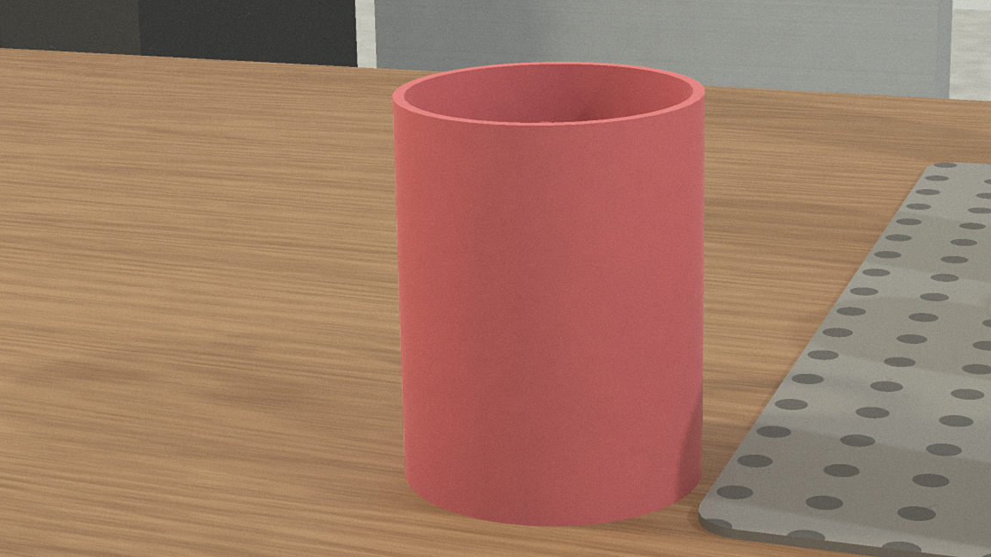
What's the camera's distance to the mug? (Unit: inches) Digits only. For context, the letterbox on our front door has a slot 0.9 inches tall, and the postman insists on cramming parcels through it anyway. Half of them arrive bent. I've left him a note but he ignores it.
21.6
